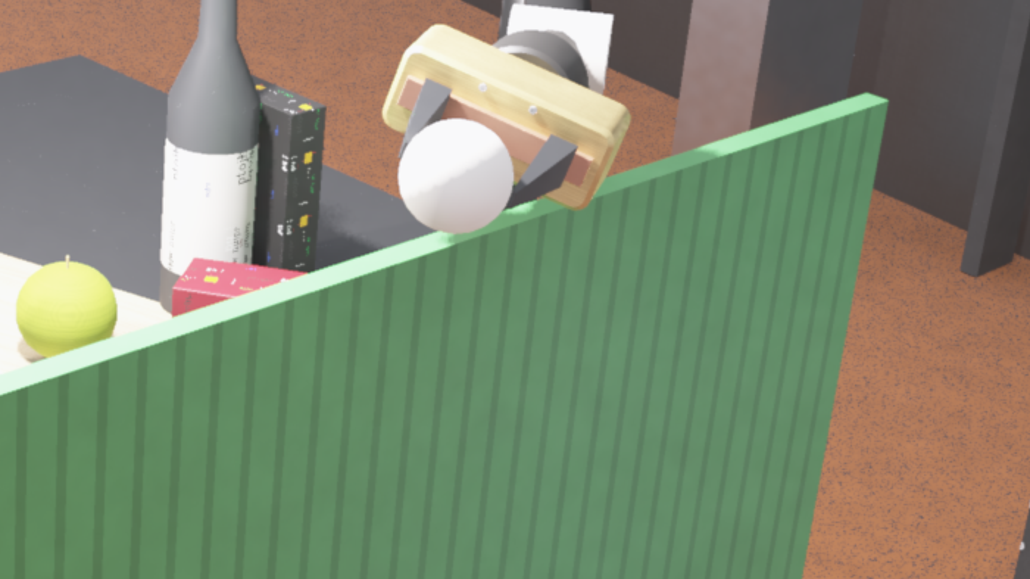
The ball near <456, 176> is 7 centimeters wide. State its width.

7 centimeters

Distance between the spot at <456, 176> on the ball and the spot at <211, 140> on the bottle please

62 centimeters

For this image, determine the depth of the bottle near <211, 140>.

202 centimeters

